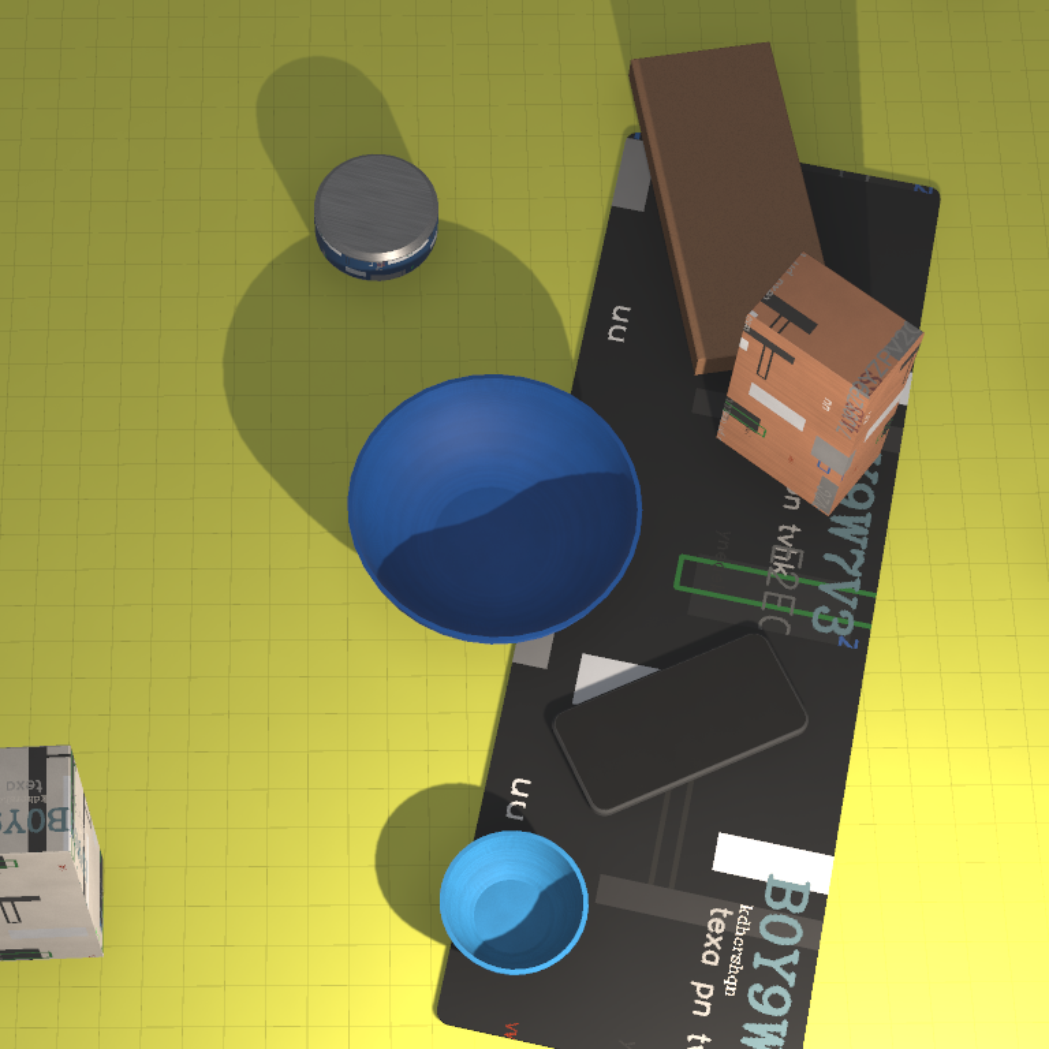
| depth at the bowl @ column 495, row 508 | 1.9 metres |
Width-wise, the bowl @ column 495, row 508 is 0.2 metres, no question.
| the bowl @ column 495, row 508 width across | 0.2 metres |
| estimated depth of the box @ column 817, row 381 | 1.9 metres |
